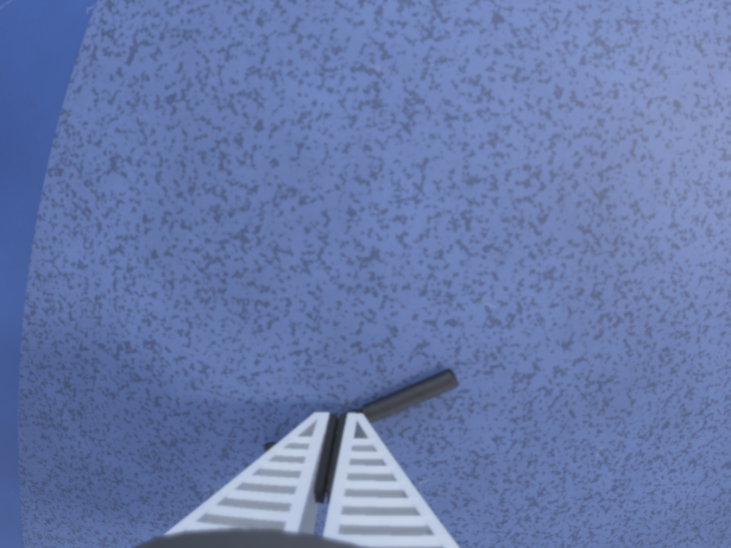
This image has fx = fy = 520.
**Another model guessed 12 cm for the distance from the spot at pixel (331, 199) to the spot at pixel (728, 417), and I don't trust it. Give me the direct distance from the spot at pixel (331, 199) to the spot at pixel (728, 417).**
They're about 16.5 cm apart.

